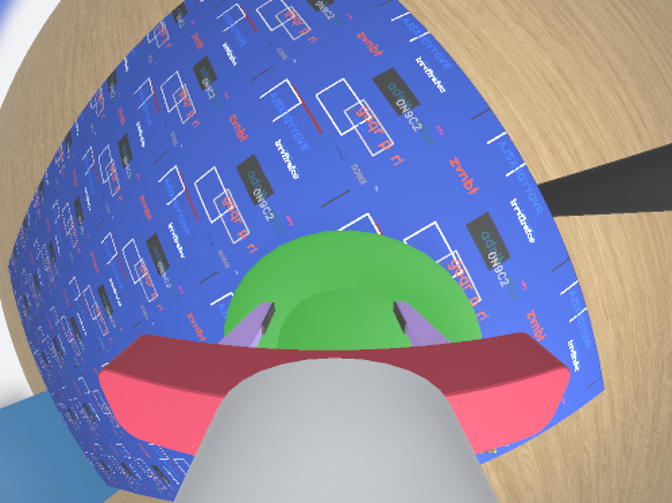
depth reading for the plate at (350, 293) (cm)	25.6
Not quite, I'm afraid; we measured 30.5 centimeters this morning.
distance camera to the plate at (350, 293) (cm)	30.5
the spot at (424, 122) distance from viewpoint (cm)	27.6
